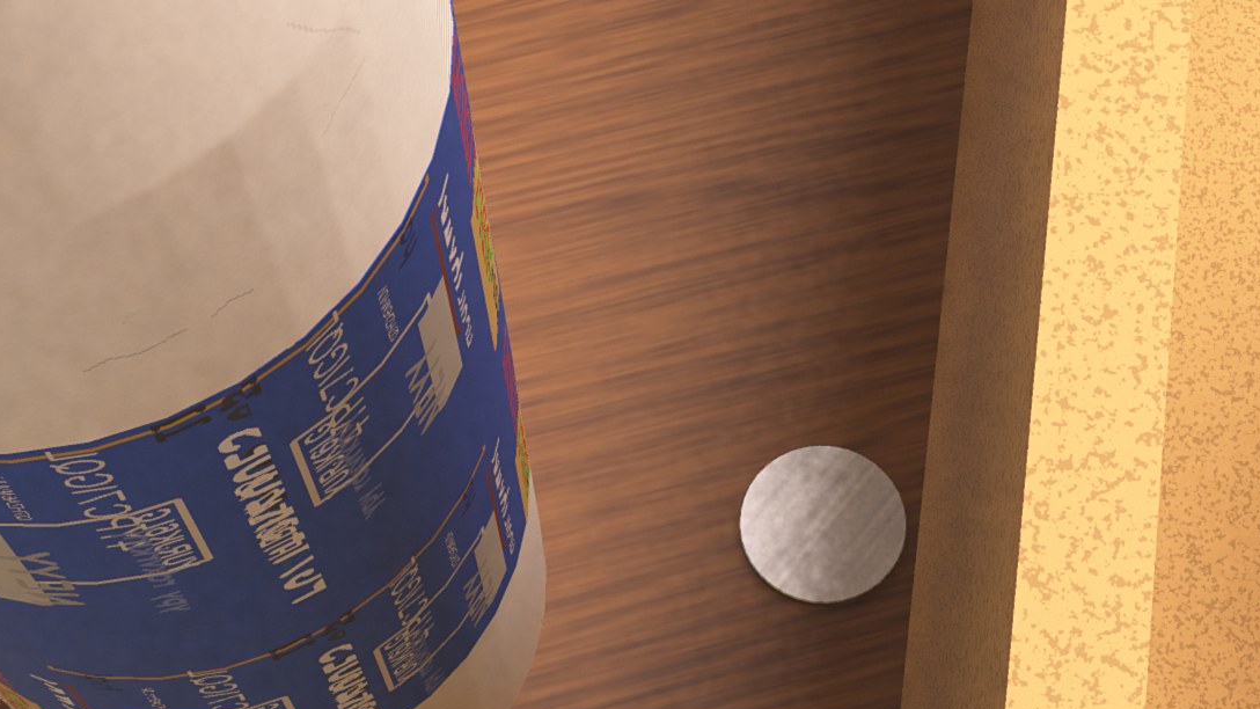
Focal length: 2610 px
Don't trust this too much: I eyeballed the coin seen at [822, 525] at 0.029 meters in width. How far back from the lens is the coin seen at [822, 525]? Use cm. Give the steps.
Physical size ≈ 2.4 cm
Edge pixels: (739, 525), (906, 525)
Size in the image = 906 - 739 = 167 px
Distance from the camera = focal length × physical size / size in the image = 2610 × 2.4 / 167 = 37.5 cm
